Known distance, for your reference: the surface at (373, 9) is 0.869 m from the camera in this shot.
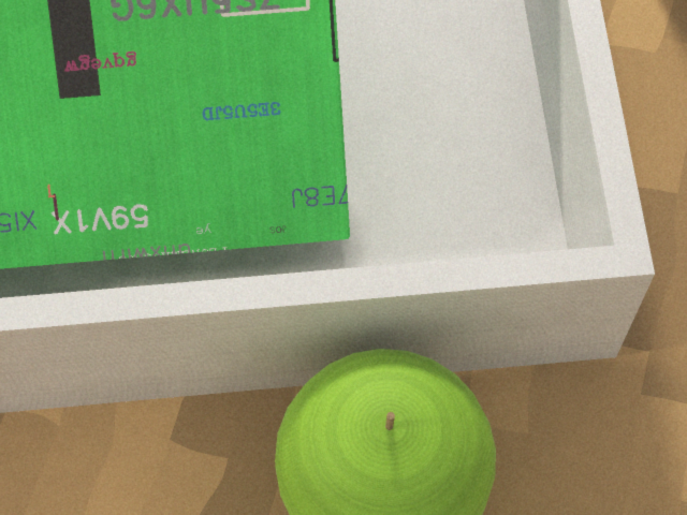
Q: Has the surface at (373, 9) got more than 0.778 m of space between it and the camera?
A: Yes.
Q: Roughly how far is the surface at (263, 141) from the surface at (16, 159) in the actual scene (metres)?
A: 0.111 m.
